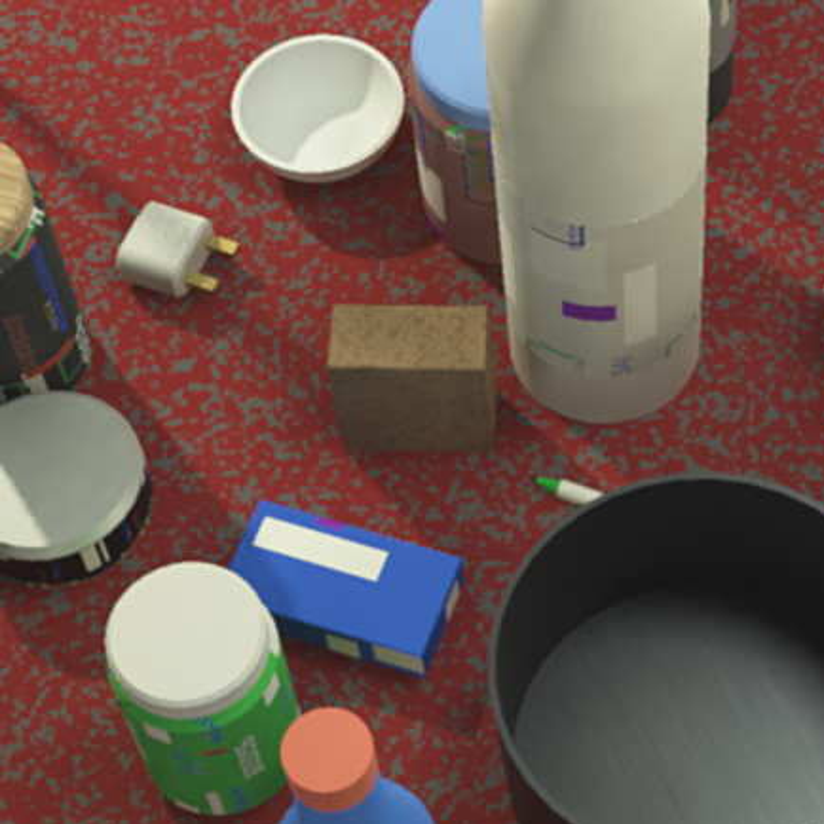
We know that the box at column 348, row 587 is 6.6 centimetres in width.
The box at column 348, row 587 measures 6.6 centimetres across.
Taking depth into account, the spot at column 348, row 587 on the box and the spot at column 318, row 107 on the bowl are 34 centimetres apart.
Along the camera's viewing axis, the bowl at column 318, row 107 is 155.3 centimetres out.
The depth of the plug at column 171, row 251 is 147.3 centimetres.
